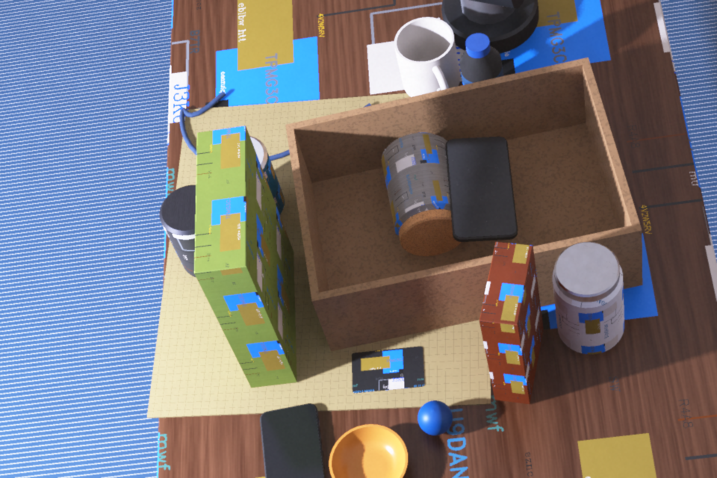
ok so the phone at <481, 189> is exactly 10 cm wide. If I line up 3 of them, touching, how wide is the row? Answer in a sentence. It works out to 30 cm.
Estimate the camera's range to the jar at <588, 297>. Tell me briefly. 210 cm.
